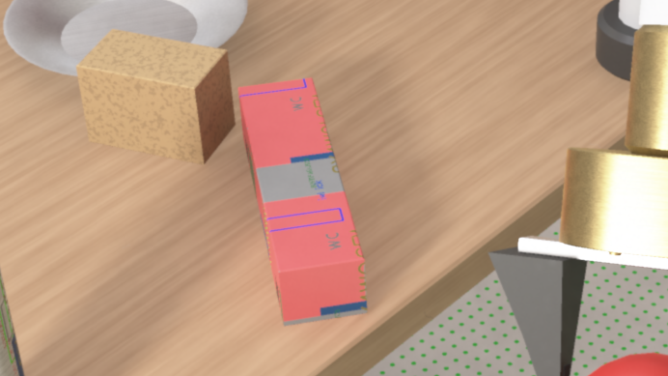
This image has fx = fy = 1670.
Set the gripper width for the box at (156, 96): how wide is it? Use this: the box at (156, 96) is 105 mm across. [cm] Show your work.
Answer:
Real size ~ 10.5 cm, as given
No estimate is needed, so the answer is 10.5 cm.
